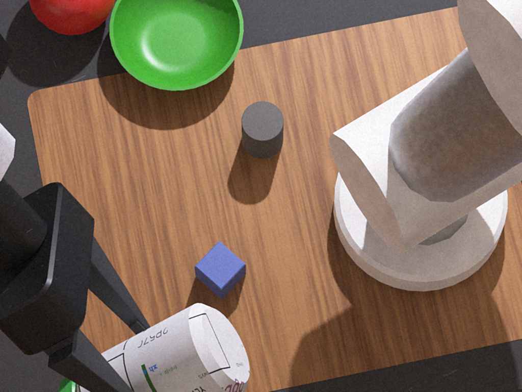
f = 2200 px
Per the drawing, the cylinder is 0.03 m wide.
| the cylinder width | 0.03 m |
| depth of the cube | 1.58 m |
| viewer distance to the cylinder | 1.6 m |
